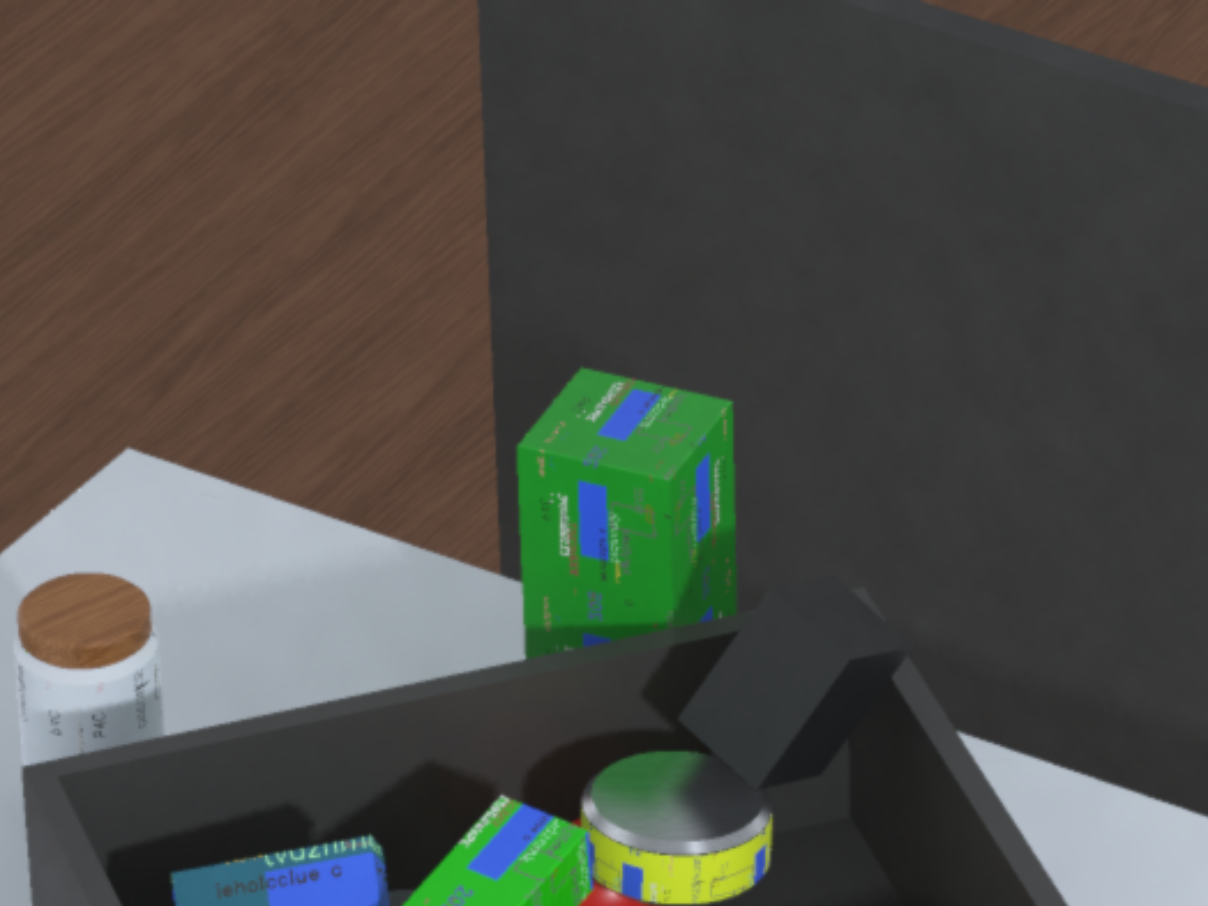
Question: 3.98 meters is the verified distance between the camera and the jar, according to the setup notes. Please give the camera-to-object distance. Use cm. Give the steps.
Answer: Depth ≈ 398.0 cm (your figure)
There's nothing to calculate: the depth is 398.0 cm.
